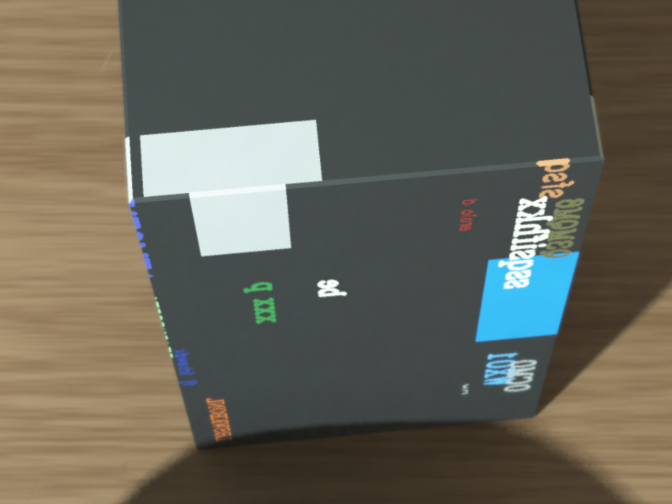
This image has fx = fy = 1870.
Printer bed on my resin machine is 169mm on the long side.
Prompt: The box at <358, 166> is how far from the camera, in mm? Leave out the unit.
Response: 370

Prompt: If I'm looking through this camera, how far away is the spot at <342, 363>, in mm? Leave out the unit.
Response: 466

